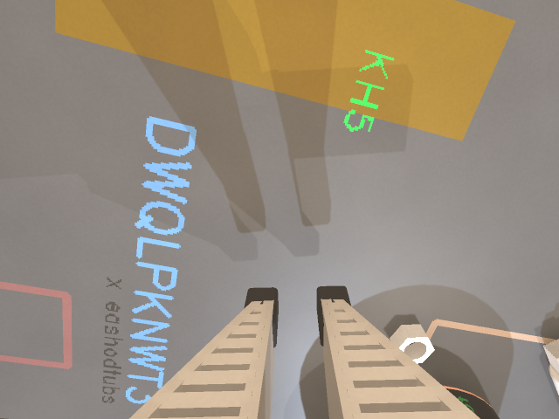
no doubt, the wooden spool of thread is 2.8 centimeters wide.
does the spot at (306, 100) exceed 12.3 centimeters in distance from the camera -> No
